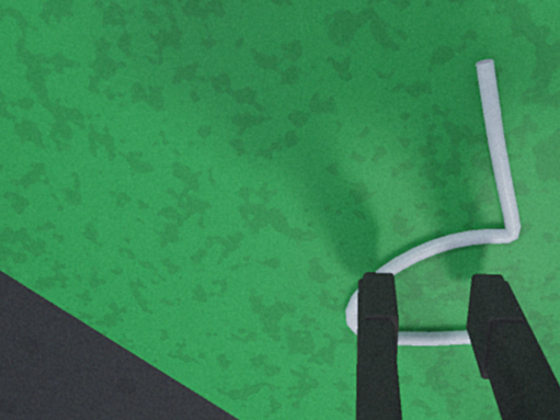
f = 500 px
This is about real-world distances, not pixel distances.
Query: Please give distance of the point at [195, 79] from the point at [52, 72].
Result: around 44 mm
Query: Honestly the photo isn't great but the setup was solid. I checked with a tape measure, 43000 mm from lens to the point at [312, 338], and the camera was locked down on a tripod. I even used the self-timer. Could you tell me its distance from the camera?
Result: I think there's been a mix-up: it looks like 191 mm, not 43000 mm.
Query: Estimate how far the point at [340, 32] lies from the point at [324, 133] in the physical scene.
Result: around 30 mm
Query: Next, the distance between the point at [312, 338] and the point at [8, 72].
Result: around 135 mm
